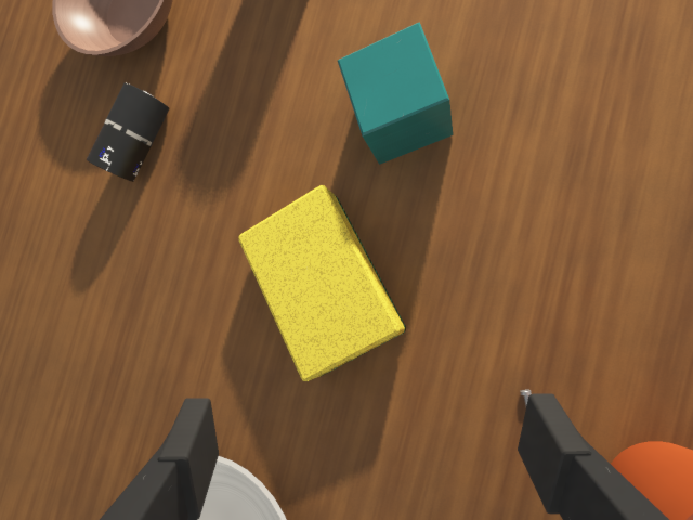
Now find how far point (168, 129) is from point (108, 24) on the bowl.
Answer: Somewhere around 111 mm.
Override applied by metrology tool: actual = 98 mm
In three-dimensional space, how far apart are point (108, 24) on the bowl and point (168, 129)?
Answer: It comes to 98 mm.
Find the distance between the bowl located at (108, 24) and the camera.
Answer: That's 314 mm.
